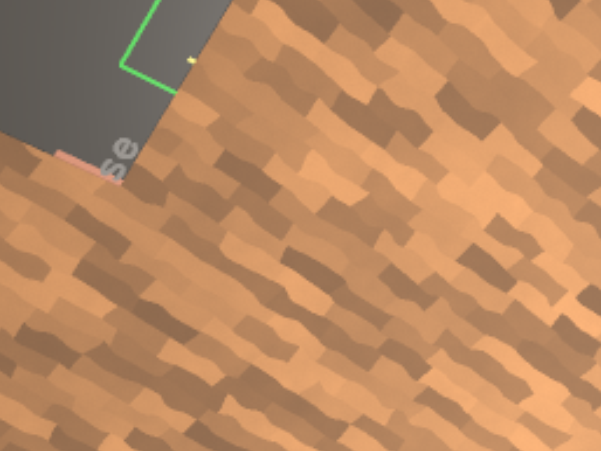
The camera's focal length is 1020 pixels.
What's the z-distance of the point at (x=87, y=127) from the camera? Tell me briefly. Roughly 369mm.
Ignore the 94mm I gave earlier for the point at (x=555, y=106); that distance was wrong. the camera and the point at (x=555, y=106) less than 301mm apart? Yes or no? No
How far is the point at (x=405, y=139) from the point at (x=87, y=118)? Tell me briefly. Somewhere around 140mm.
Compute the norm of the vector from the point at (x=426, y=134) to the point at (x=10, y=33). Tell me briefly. Straight line: 182mm.
